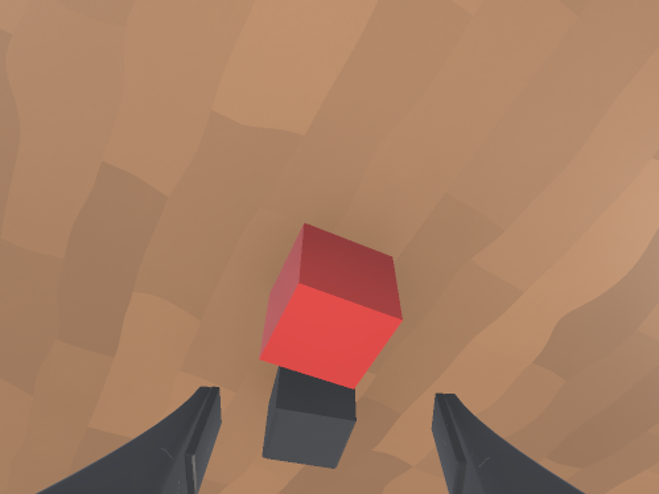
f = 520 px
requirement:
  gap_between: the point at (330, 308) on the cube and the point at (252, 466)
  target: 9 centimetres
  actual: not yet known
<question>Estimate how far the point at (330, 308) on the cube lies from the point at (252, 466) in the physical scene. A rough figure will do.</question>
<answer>11 centimetres</answer>
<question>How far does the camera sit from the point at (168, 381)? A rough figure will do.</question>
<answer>17 centimetres</answer>
